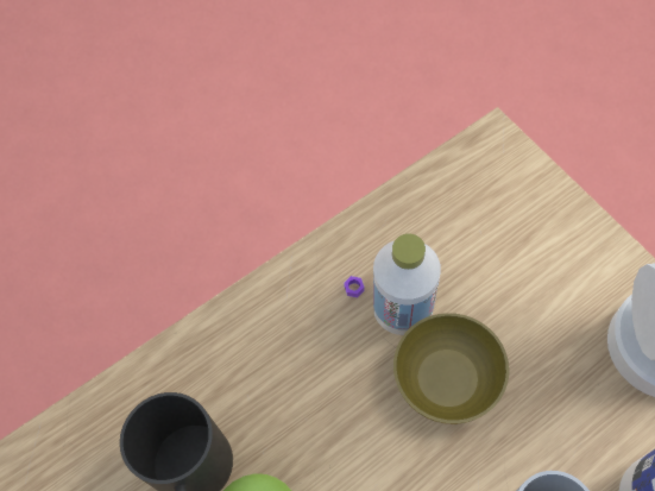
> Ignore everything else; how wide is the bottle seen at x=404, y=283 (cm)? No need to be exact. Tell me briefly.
The bottle seen at x=404, y=283 measures 6 cm across.
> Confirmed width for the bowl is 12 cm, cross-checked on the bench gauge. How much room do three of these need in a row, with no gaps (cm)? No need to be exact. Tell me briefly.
That comes to 36 cm.
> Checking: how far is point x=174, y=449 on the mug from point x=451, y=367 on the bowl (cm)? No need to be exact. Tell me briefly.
Between point x=174, y=449 on the mug and point x=451, y=367 on the bowl, the distance is 31 cm.
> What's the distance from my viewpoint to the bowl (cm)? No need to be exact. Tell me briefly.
In camera coordinates, the bowl has a depth of 84 cm.
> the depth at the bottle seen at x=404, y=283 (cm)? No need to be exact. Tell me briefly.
The z-distance from the camera to the bottle seen at x=404, y=283 is 76 cm.
